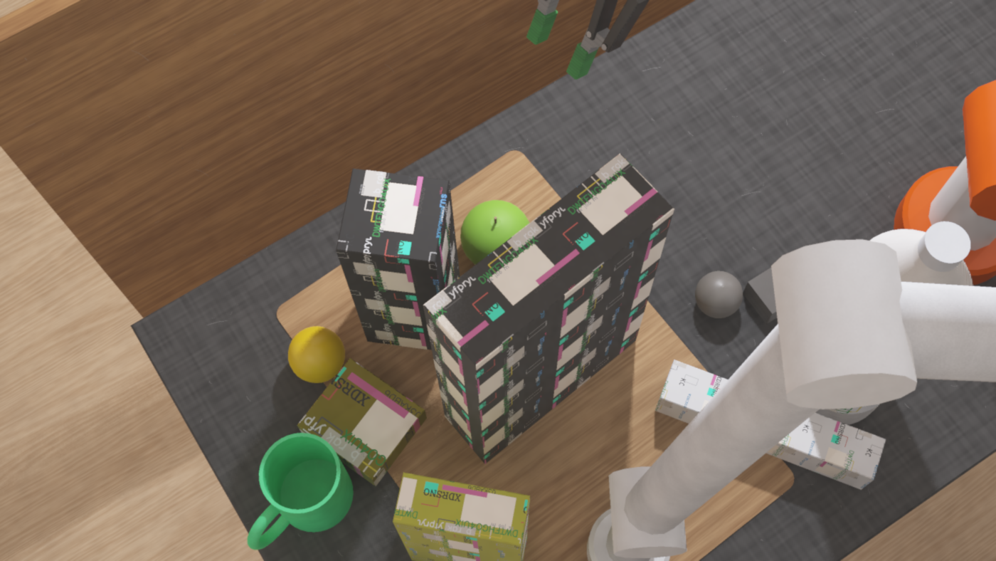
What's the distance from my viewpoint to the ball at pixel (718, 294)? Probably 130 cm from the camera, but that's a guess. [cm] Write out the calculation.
Physical size ≈ 4.1 cm
Endpoints: (695, 294), (742, 294)
Size in pixels = 742 - 695 = 47 px
Focal length ≈ 1230 px
Distance from the camera = focal length · physical size / size in pixels = 1230 · 4.1 / 47 = 107.3 cm
